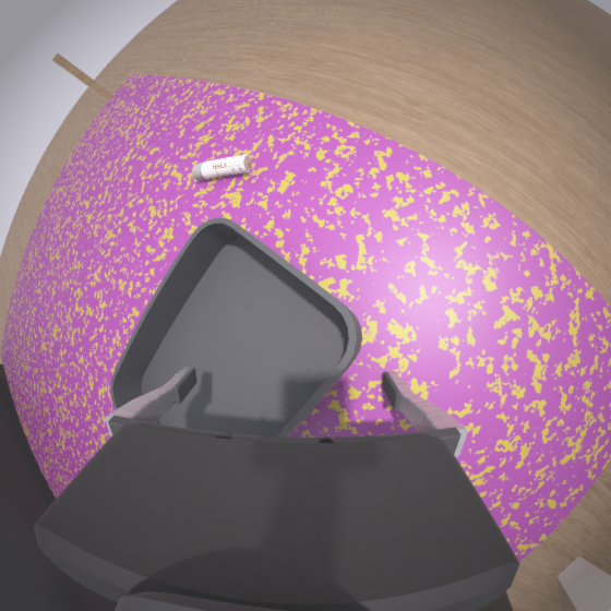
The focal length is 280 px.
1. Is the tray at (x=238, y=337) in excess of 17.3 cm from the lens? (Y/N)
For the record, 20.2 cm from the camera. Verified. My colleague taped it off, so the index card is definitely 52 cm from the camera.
Y.
